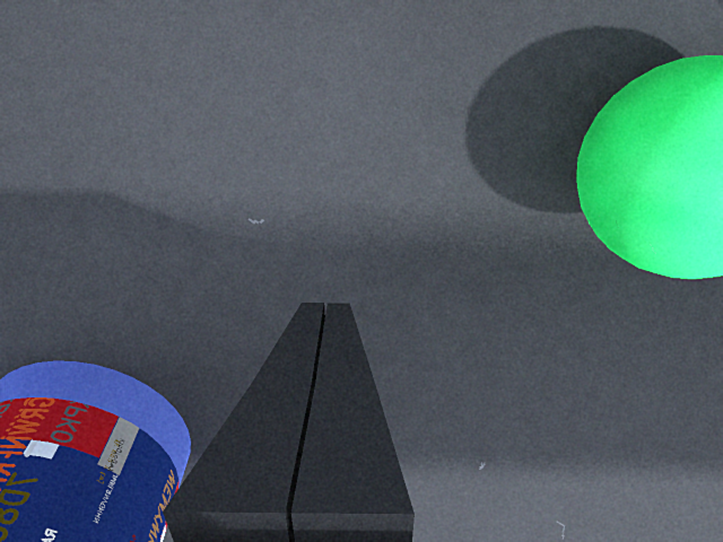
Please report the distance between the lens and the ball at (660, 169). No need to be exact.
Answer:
It's roughly 10 cm from the lens.
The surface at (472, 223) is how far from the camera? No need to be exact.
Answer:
Close to 15 cm.
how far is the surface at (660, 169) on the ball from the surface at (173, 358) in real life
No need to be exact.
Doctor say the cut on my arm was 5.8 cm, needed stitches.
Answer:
Looks like 14 cm.
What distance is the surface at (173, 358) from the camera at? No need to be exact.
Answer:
17 cm from the camera.
